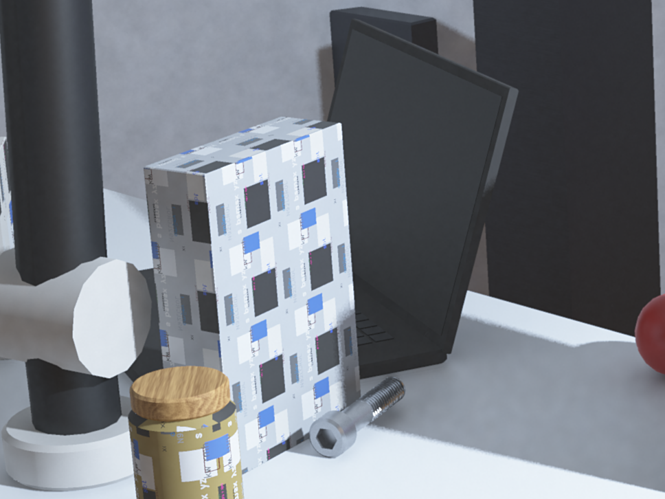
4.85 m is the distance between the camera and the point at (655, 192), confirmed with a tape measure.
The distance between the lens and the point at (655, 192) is 4.85 m.
